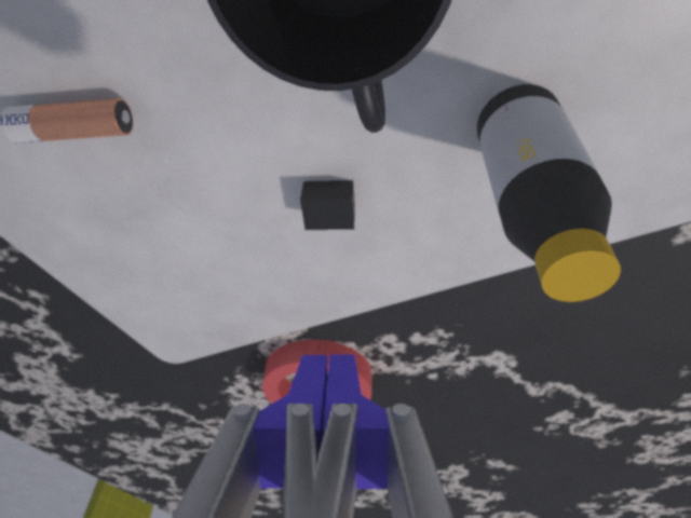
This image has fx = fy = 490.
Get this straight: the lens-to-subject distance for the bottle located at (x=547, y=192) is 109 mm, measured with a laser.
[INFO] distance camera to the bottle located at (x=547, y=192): 109 mm
